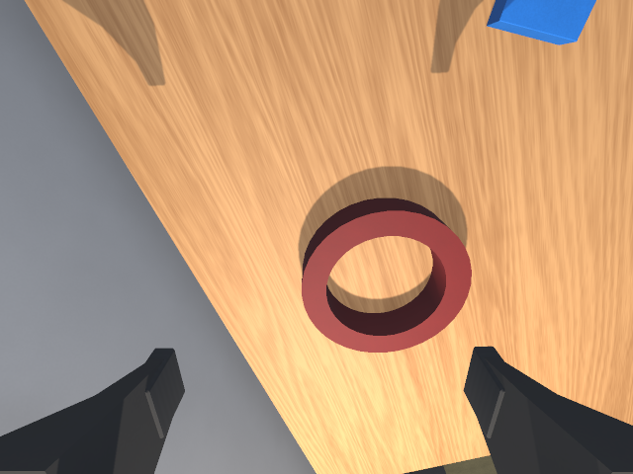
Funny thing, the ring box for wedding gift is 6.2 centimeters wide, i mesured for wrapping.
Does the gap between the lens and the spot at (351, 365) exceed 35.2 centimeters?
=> no
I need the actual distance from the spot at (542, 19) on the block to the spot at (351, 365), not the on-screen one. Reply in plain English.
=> The direct distance between the spot at (542, 19) on the block and the spot at (351, 365) works out to 25 centimeters.
